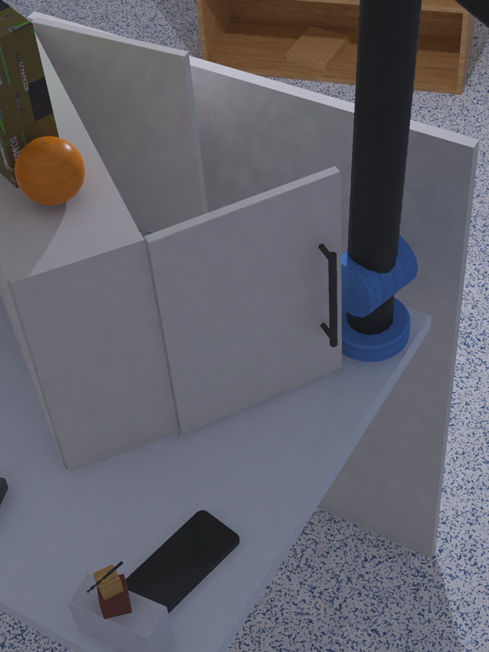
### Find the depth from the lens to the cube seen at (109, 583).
Roughly 1.27 m.

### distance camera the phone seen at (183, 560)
Roughly 1.42 m.

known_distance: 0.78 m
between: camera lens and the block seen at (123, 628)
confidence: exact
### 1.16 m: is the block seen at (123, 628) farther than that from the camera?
No.

